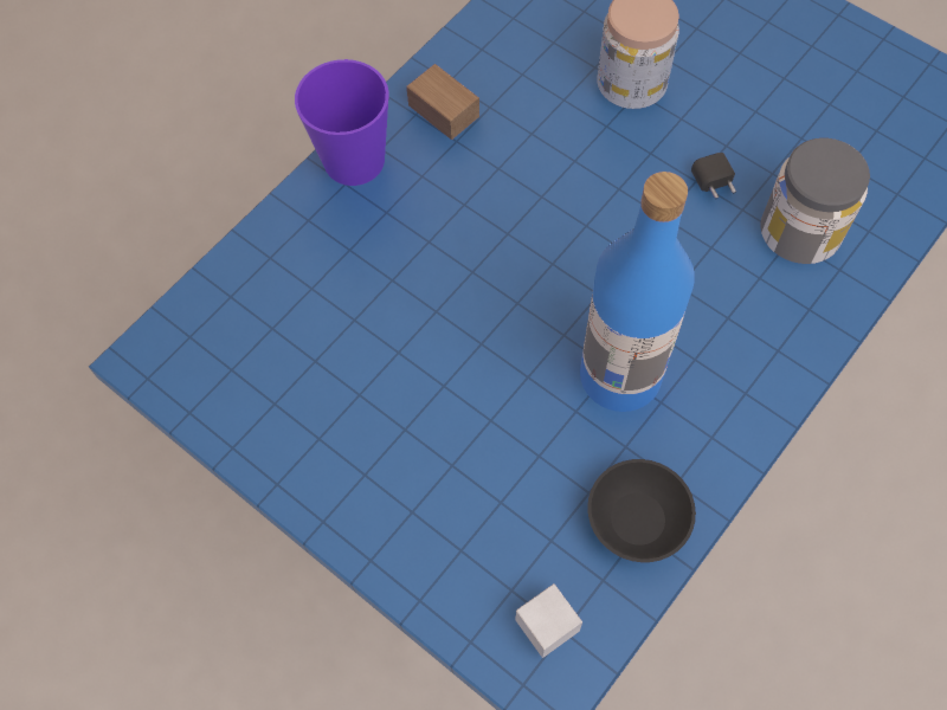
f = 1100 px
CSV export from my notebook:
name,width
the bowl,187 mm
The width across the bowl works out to 187 mm.
